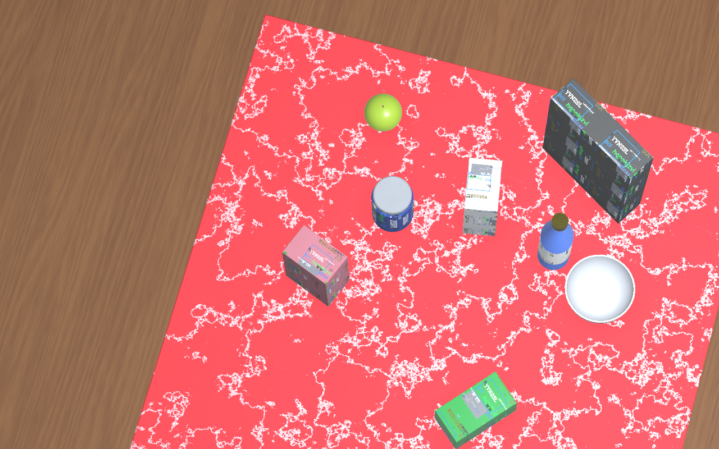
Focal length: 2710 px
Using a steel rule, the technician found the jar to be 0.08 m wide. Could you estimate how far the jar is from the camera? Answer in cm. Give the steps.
Real span = 8.0 cm, as given
Endpoints: (372, 204), (413, 204)
Apparent span = 413 - 372 = 41 px
Distance from the camera = focal length * real span / apparent span = 2710 * 8.0 / 41 = 528.8 cm
